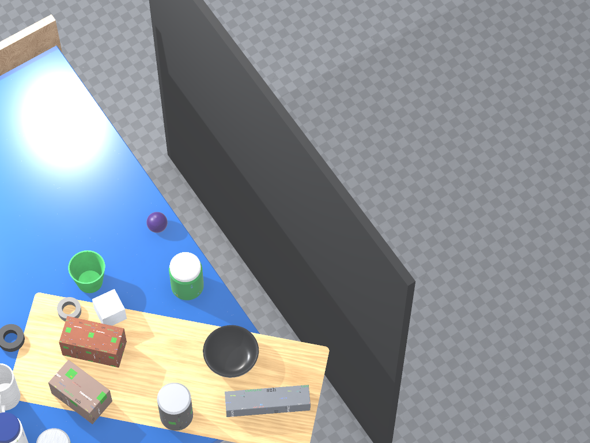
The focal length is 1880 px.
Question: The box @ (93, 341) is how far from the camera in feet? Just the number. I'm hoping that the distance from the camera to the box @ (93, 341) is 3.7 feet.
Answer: 13.7

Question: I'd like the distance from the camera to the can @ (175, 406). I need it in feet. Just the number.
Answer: 13.4

